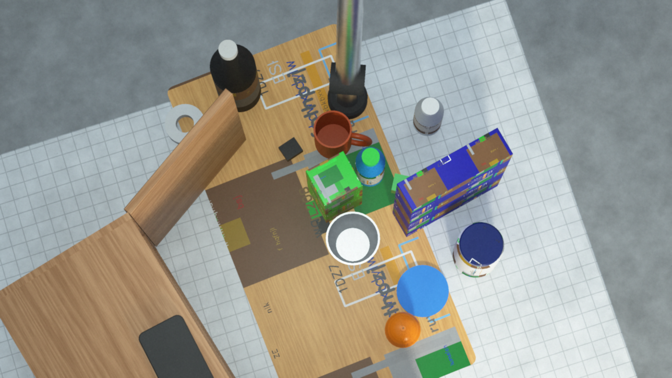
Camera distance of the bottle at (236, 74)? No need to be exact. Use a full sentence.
The distance from the camera to the bottle at (236, 74) is 2.8 m.
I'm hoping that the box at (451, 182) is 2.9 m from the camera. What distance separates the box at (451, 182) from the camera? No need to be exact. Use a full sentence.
The camera is separated from the box at (451, 182) by 2.7 m.
